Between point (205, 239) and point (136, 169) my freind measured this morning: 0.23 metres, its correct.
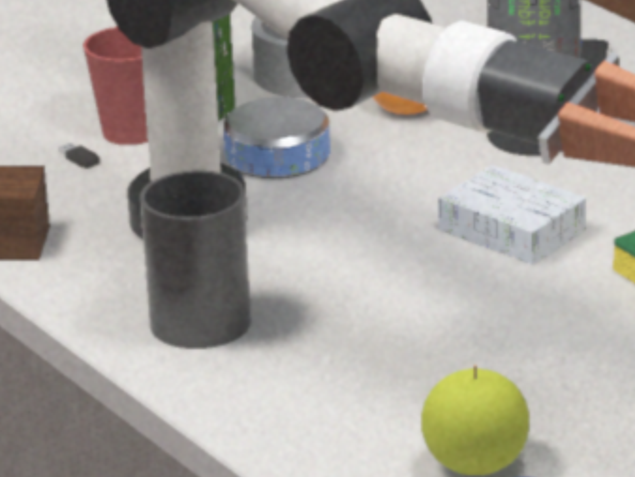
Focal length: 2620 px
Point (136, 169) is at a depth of 1.62 metres.
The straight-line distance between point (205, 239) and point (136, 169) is 0.23 metres.
